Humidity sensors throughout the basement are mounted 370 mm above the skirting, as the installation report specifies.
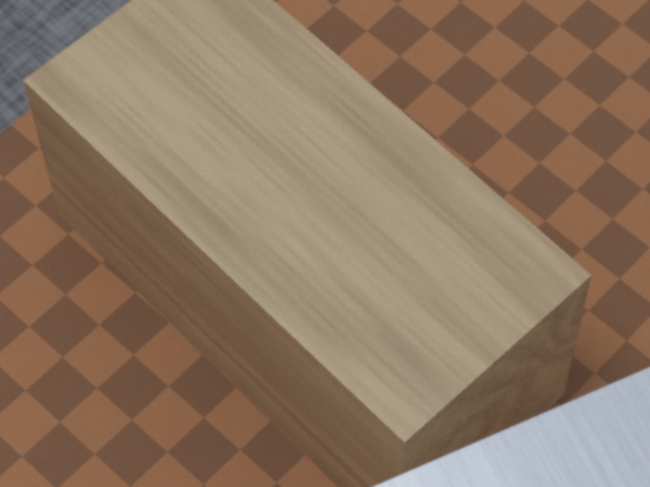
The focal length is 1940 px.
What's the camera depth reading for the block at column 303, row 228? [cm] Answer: 43.4
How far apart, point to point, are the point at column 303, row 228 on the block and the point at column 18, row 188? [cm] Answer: 11.1
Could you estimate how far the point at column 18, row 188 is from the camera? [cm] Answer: 51.4
